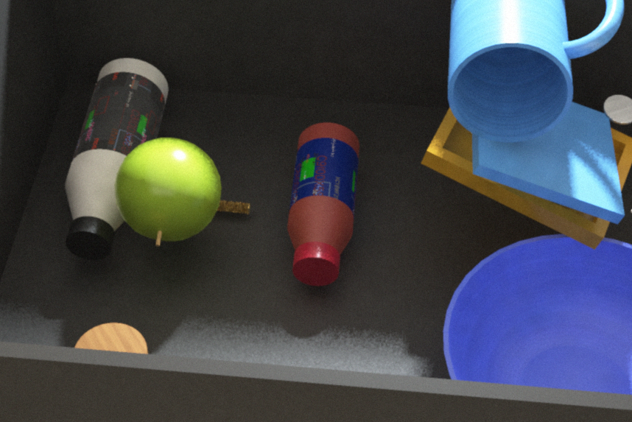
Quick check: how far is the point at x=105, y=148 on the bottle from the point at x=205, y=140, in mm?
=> 101
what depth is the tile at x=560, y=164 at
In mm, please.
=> 704
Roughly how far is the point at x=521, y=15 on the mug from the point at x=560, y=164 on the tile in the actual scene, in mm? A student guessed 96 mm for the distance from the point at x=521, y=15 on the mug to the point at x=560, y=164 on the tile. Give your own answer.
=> 98
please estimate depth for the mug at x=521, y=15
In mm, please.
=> 666
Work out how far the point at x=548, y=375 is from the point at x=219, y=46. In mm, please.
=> 339
